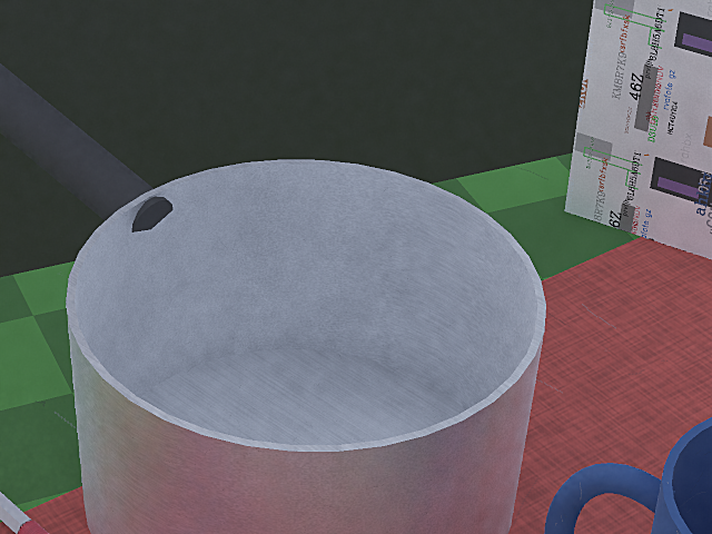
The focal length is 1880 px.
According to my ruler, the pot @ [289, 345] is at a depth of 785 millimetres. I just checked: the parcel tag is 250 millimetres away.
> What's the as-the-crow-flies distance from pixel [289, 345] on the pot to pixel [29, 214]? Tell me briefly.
Straight line: 477 millimetres.
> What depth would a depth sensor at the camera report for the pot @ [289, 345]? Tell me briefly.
785 millimetres, going by the figure you gave.
